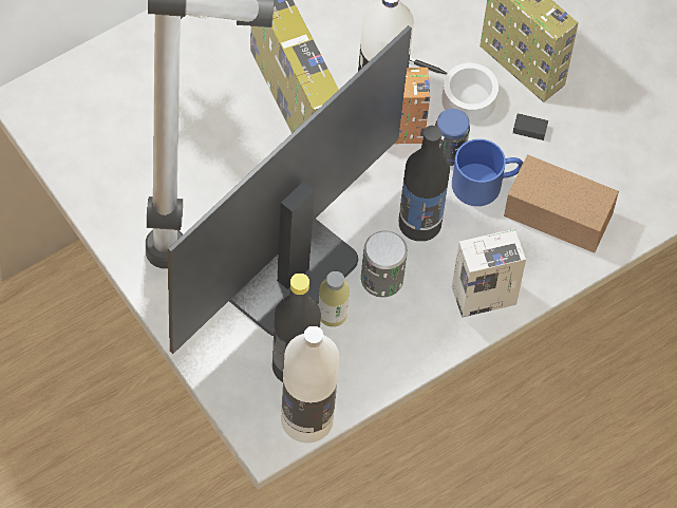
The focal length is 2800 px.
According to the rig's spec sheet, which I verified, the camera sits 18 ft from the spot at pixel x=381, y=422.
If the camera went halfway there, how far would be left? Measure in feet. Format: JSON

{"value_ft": 9}

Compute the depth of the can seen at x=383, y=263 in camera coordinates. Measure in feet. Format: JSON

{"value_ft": 16}

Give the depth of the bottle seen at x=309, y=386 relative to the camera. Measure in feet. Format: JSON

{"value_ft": 15}

